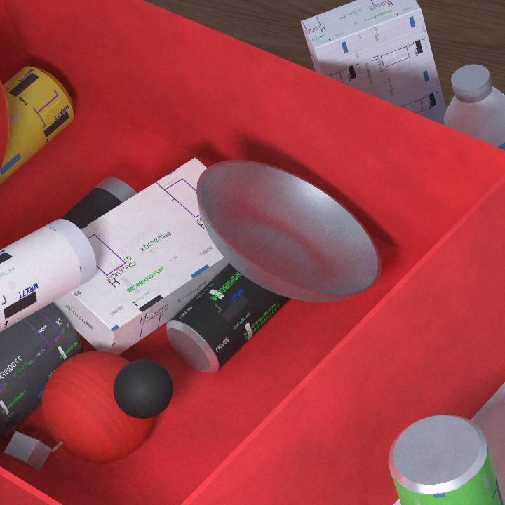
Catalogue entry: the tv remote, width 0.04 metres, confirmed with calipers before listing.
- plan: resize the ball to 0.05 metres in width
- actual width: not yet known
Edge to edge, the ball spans 0.04 metres.
